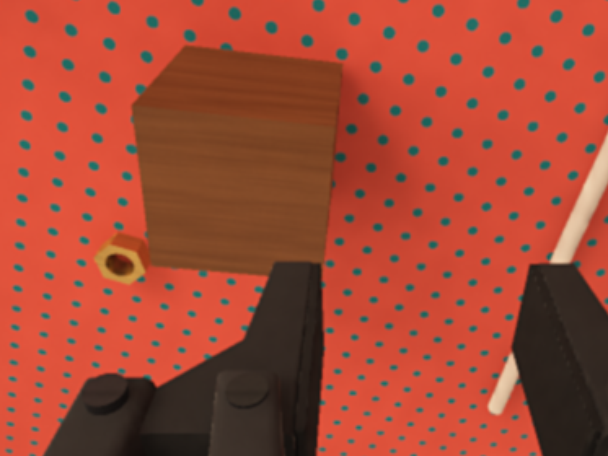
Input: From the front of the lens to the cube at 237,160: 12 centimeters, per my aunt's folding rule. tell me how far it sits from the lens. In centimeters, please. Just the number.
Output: 12
